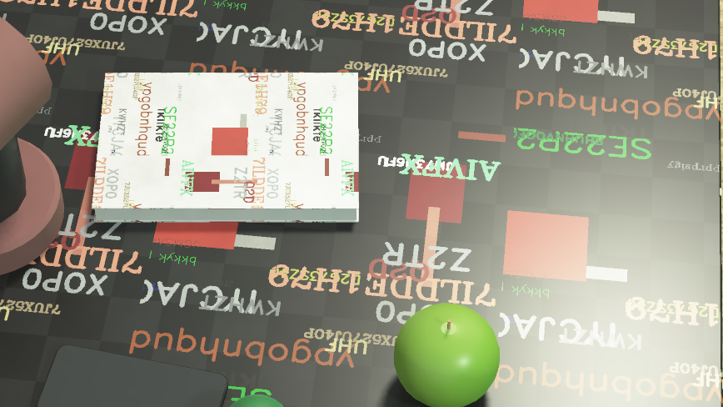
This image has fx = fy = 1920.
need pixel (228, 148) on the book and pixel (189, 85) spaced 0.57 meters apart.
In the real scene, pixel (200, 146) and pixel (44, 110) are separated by 0.15 meters, point to point.
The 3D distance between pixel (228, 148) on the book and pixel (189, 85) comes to 0.08 meters.
